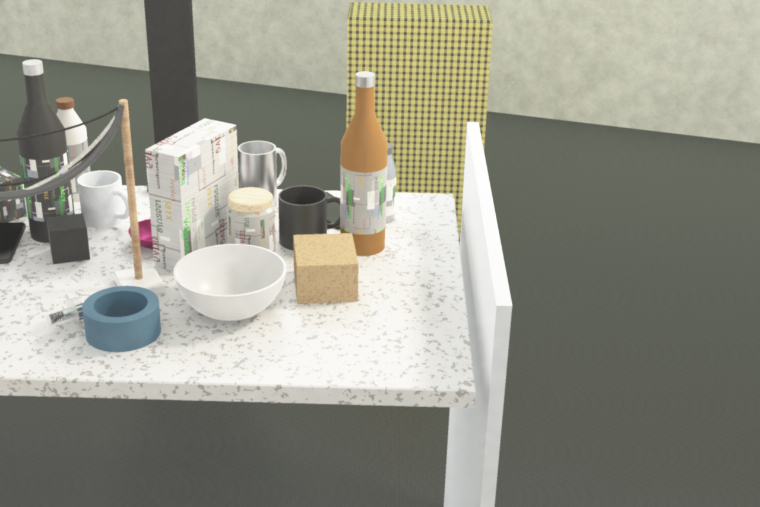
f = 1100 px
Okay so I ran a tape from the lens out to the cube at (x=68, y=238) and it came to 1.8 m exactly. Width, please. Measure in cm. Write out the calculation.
Distance ~ 180.0 cm (given)
Edges: (49, 241), (87, 236)
Size in the image = sqrt((87 - 49)**2 + (241 - 236)**2) = 38 px
Physical size = distance * size in the image / focal length = 180.0 * 38 / 1100 = 6.2 cm
